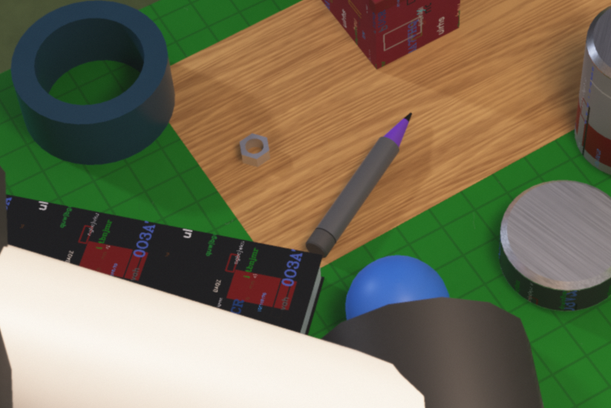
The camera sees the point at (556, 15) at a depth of 132 centimeters.
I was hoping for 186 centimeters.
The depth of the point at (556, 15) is 132 centimeters.
